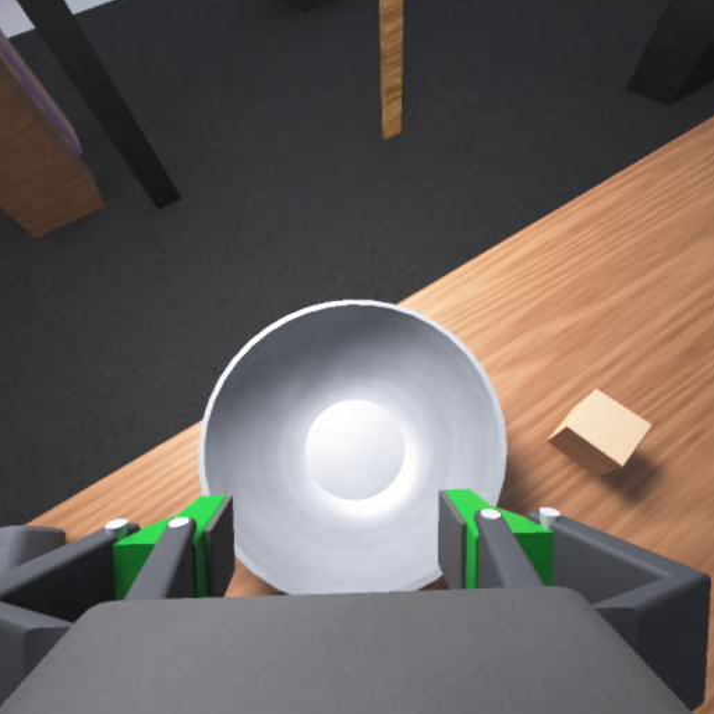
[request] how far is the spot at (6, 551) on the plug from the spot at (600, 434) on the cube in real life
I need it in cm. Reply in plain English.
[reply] From the spot at (600, 434) on the cube to the spot at (6, 551) on the plug it is 31.2 centimeters.
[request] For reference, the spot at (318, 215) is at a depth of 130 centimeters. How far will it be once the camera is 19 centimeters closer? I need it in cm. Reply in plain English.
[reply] That would be 111 centimeters.
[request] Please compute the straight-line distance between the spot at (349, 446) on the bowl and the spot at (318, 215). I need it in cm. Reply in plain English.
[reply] Measured point to point, the spot at (349, 446) on the bowl and the spot at (318, 215) are 123.4 centimeters apart.
